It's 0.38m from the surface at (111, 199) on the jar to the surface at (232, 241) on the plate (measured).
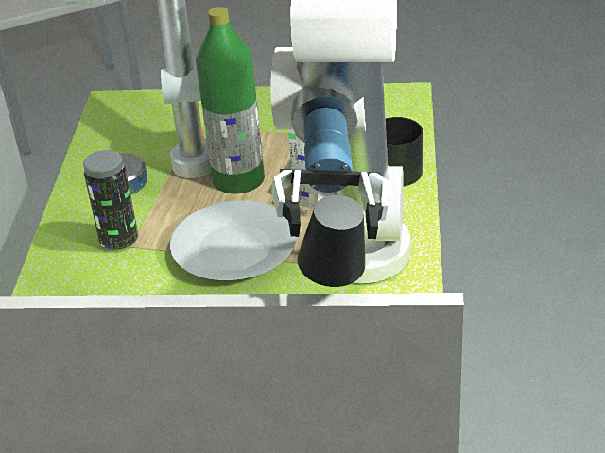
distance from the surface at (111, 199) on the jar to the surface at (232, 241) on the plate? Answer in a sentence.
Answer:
Between the surface at (111, 199) on the jar and the surface at (232, 241) on the plate, the distance is 0.38m.
